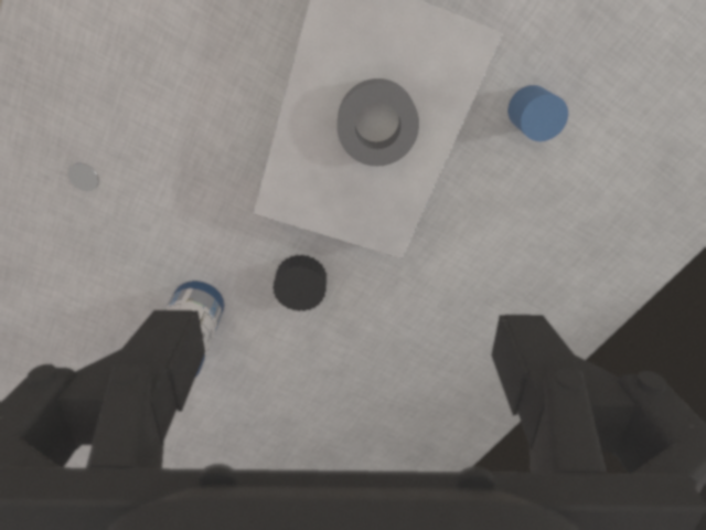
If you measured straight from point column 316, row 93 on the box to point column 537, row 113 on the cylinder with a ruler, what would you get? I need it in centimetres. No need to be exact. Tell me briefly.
About 16 centimeters, straight-line.
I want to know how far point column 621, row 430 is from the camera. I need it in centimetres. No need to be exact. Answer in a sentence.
It's 9 centimeters away.
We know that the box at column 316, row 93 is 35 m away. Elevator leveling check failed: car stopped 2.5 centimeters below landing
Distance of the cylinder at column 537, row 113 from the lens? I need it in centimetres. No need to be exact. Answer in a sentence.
It's roughly 36 centimeters from the lens.
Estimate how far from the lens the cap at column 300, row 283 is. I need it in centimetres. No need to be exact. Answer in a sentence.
It's about 45 centimeters away.
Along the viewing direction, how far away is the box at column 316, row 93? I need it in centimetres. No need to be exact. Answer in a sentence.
35 m can't be right. It looks like about 35 centimeters.
